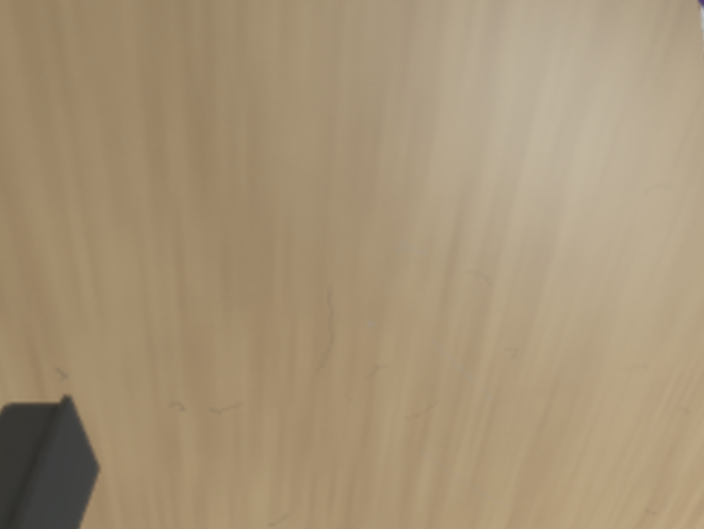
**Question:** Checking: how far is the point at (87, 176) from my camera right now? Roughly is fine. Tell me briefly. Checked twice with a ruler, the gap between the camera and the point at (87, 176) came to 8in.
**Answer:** The answer is 8in.

